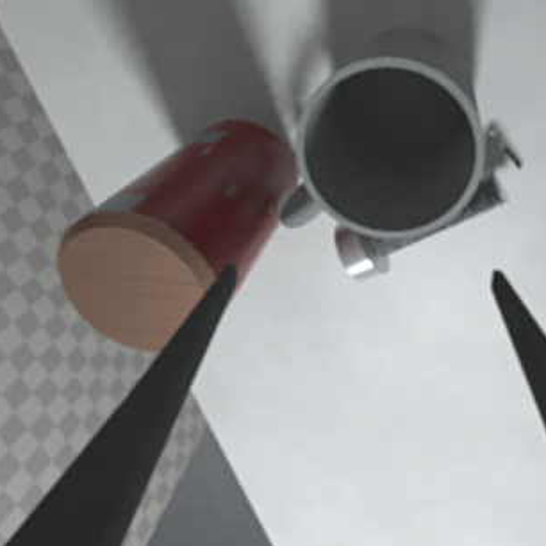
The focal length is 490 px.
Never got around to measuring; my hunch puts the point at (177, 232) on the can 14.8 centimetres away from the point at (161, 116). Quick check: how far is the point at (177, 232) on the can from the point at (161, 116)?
13.5 centimetres
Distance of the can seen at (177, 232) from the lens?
18.5 centimetres
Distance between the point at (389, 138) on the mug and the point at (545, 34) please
9 centimetres
